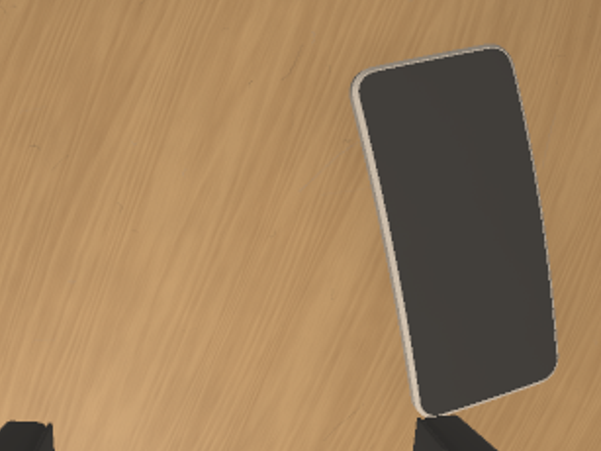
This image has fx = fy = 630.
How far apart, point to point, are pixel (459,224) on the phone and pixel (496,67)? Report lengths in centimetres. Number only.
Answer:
6.3
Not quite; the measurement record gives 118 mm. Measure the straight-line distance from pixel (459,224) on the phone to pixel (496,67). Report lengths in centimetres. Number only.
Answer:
11.8
